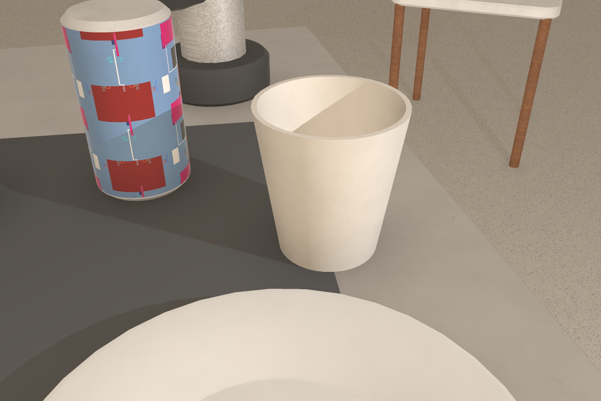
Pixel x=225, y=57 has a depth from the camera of 533 millimetres.
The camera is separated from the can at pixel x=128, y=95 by 356 millimetres.
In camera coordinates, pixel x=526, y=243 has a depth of 1408 millimetres.
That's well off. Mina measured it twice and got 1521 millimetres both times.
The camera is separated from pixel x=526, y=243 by 1521 millimetres.
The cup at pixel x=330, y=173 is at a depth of 313 millimetres.
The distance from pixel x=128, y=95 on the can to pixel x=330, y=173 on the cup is 157 millimetres.
